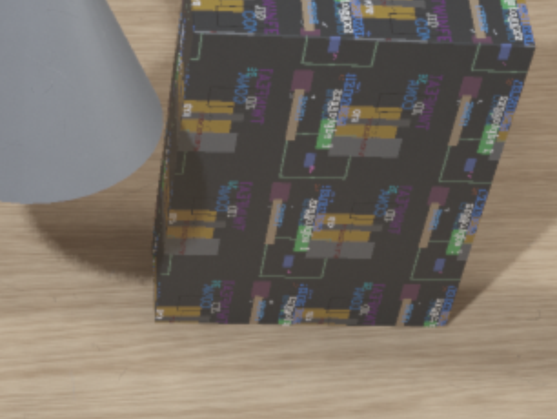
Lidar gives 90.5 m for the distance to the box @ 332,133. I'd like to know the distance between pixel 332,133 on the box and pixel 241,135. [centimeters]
roughly 4.3cm
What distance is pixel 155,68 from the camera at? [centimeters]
roughly 113.2cm
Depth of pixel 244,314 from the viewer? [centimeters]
roughly 101.2cm
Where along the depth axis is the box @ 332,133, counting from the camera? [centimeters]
90.5 m can't be right. It looks like about 90.5cm.
